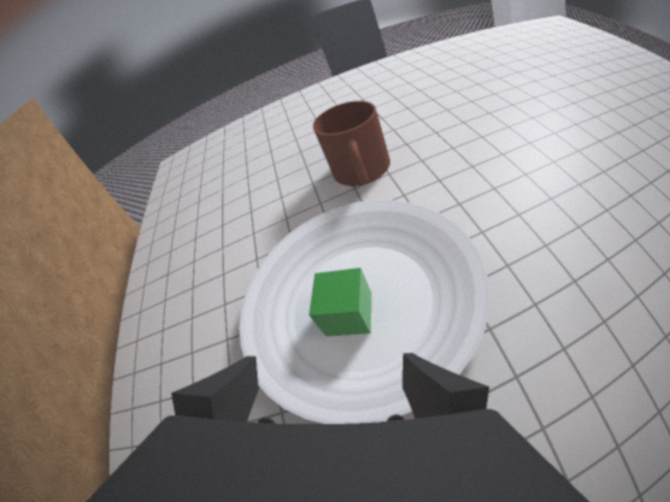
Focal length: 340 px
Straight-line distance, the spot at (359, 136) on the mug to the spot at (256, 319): 227 mm.
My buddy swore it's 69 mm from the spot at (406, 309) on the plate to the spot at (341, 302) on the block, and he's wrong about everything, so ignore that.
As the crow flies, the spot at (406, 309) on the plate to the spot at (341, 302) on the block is 63 mm.
